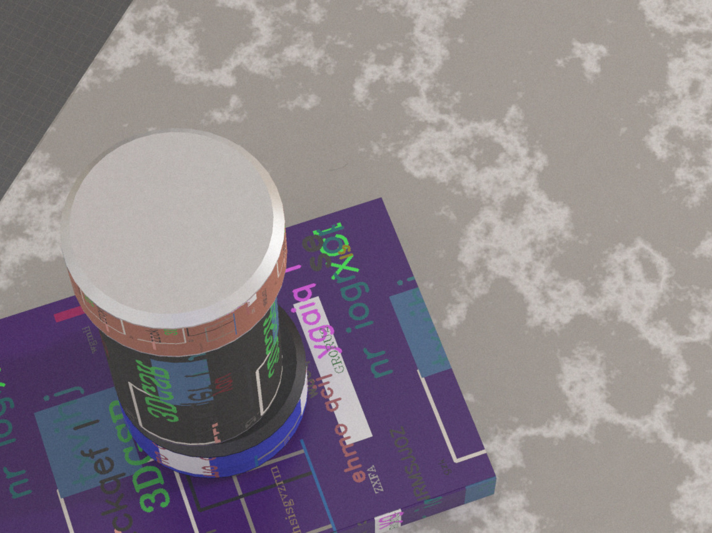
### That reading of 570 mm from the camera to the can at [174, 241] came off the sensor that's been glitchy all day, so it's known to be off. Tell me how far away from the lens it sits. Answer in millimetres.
790 mm

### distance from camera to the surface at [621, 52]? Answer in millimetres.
1061 mm

